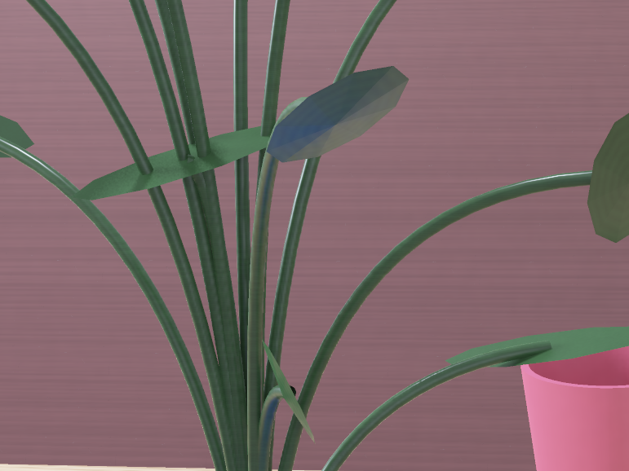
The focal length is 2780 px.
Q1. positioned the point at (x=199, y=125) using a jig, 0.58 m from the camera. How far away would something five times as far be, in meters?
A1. It works out to 2.9 m.

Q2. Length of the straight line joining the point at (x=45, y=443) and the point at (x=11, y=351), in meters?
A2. I get 0.045 m.

